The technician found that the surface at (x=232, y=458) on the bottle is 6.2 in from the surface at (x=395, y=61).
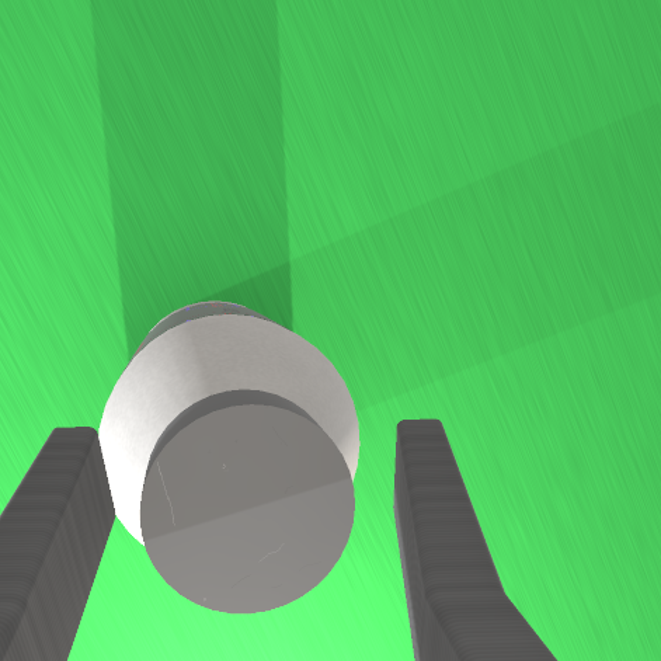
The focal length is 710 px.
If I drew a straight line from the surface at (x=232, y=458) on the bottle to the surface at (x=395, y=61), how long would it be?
Taking depth into account, the surface at (x=232, y=458) on the bottle and the surface at (x=395, y=61) are 6.2 in apart.
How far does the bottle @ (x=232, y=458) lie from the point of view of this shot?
The bottle @ (x=232, y=458) is at a depth of 3.8 in.
